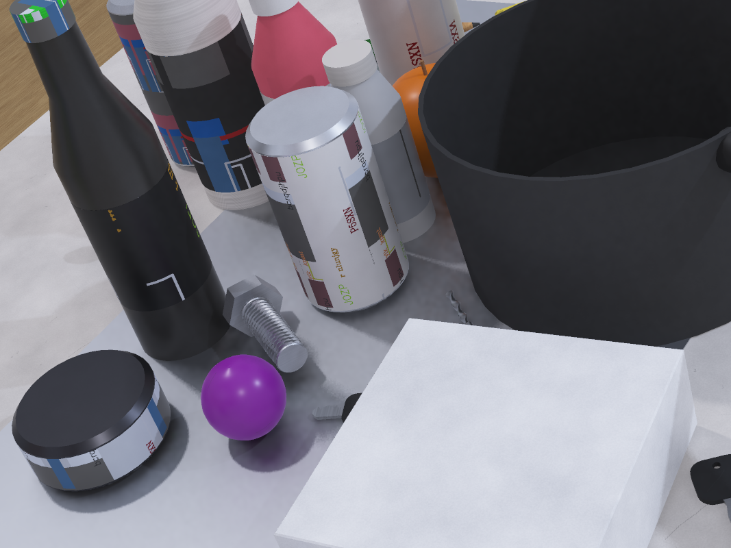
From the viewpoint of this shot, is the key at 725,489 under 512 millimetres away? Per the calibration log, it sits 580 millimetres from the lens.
no
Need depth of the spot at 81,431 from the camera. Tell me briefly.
That's 675 millimetres.
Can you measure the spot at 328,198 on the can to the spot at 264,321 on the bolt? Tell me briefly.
Straight line: 75 millimetres.
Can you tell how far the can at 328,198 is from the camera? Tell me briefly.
That's 693 millimetres.
